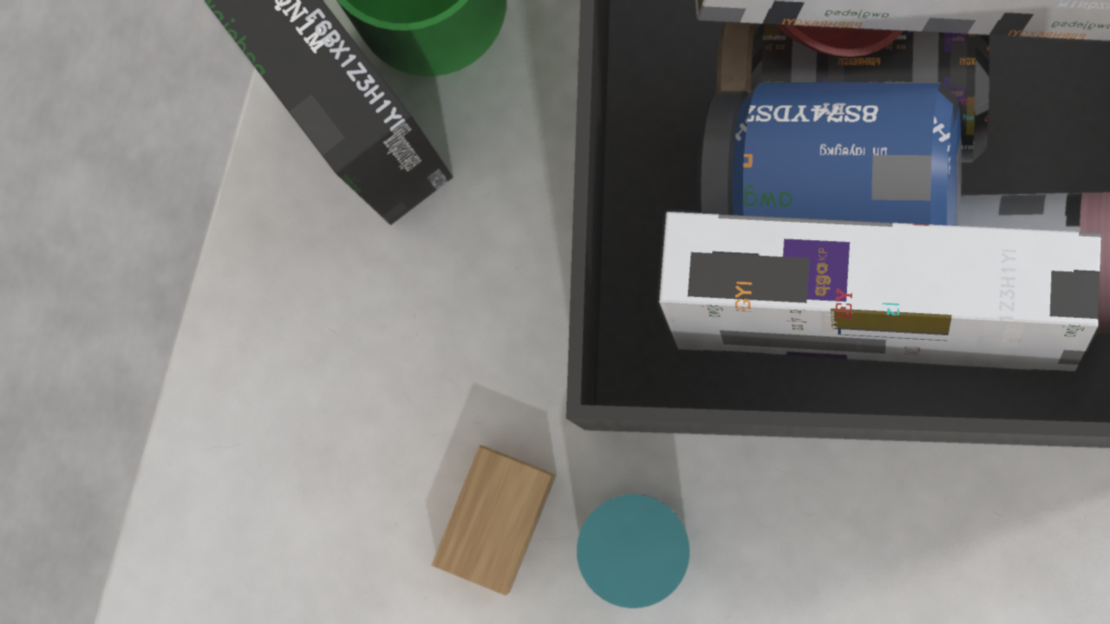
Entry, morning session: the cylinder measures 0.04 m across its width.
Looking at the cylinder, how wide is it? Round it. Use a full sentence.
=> The width of the cylinder is 0.04 m.
